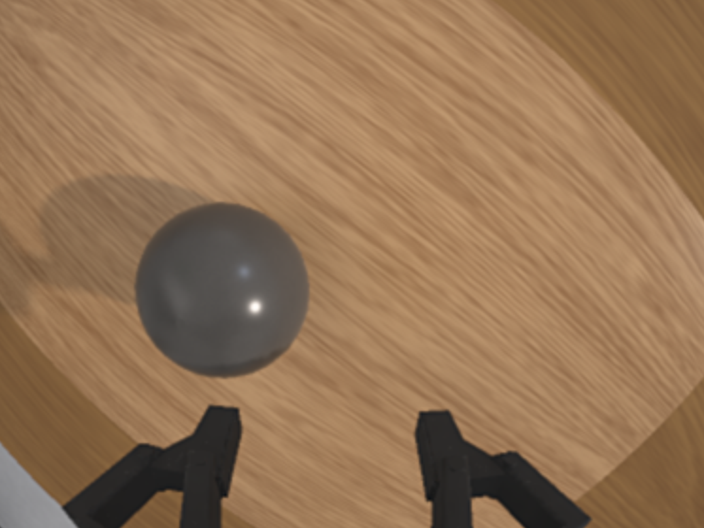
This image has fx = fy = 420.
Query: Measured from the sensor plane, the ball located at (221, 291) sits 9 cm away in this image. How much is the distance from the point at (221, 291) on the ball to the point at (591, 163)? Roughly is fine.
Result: 12 cm
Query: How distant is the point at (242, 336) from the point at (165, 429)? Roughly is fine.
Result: 11 cm
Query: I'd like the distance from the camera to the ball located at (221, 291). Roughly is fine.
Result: 9 cm
